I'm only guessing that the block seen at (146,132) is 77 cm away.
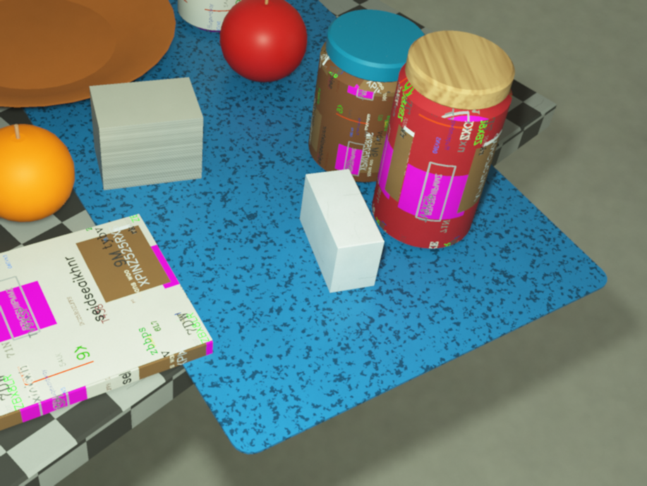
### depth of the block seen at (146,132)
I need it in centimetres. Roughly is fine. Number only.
63

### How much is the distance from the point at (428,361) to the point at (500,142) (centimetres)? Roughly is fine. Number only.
25

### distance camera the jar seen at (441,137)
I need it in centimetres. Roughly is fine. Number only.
58

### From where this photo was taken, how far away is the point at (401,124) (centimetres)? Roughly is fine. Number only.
59

